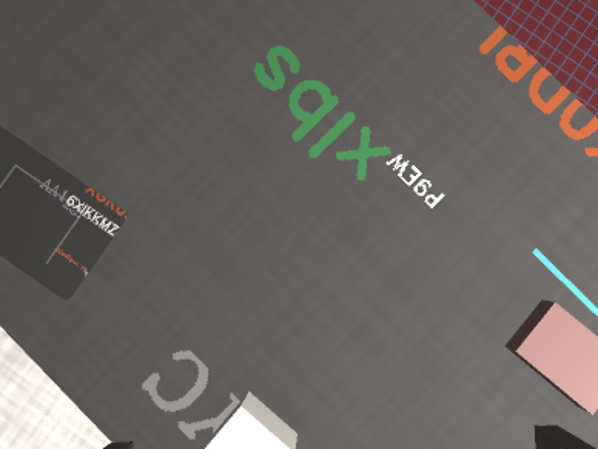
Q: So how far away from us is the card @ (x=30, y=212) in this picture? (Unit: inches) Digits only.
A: 12.8
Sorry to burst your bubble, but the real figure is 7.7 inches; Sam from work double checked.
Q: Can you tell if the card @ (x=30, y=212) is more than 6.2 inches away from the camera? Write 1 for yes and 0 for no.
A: 1
